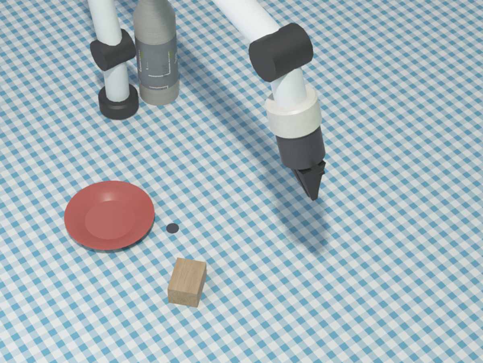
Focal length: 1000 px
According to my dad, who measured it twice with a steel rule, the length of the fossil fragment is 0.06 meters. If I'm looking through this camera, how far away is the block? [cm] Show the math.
True span ≈ 5.4 cm
Edge pixels: (170, 279), (204, 285)
Span in pixels = sqrt((204 - 170)^2 + (285 - 279)^2) = 35 px
Distance = focal length * true span / span in pixels = 1000 * 5.4 / 35 = 154.3 cm
